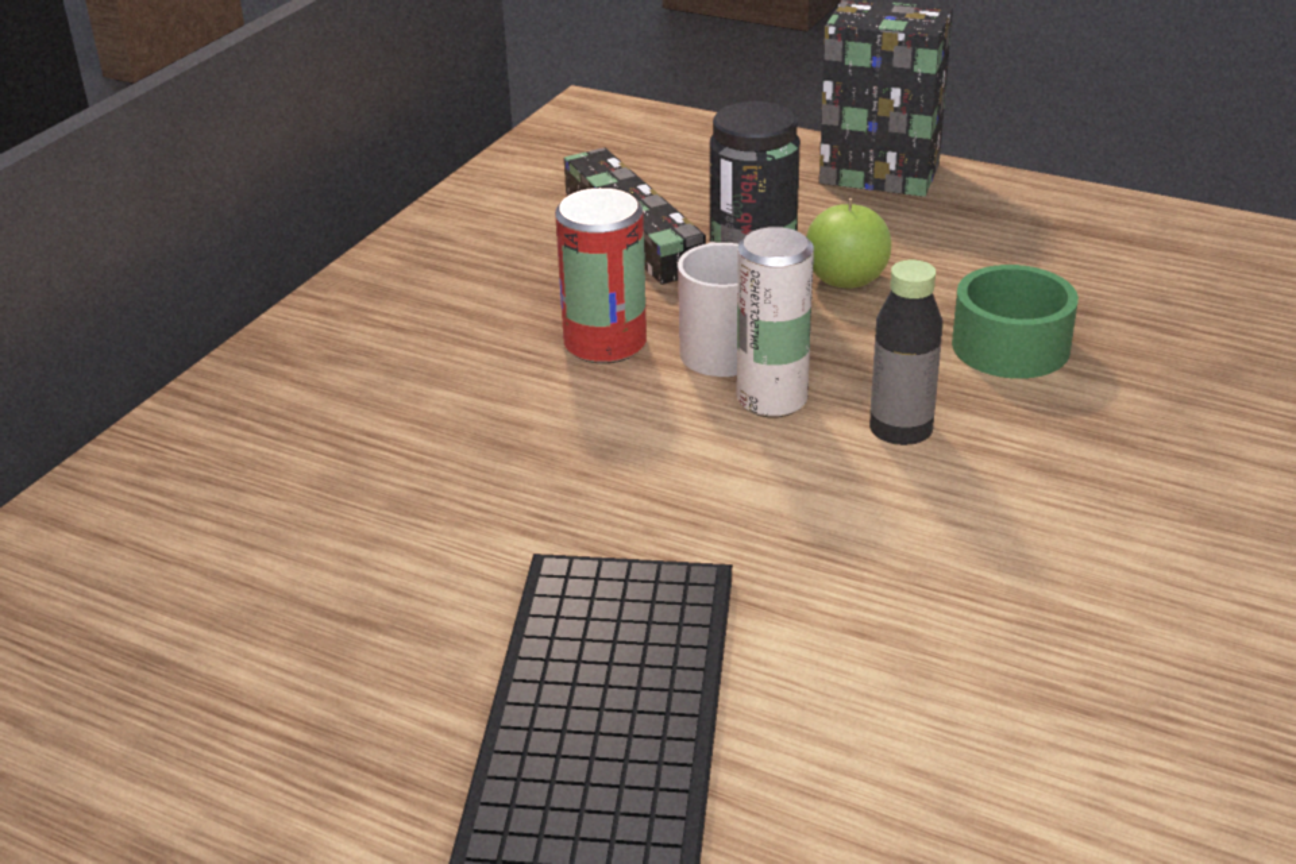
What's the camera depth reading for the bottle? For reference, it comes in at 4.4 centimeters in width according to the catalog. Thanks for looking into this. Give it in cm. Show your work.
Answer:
Actual span = 4.4 cm (as stated)
Endpoints: (875, 350), (938, 355)
Span in the image = √((938 - 875)² + (355 - 350)²) = 63 px
Focal length ≈ 1610 px
Depth = focal length · actual span / span in the image = 1610 · 4.4 / 63 = 112.4 cm
